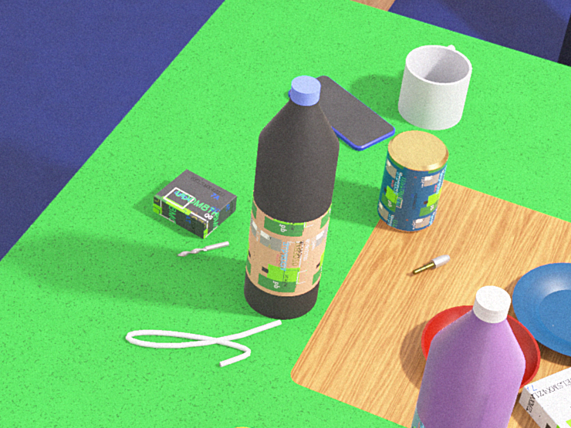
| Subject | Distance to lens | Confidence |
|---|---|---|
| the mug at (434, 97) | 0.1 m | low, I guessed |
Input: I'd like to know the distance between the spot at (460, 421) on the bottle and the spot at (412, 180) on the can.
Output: 0.46 m.
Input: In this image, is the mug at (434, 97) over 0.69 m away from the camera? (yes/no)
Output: Yes.
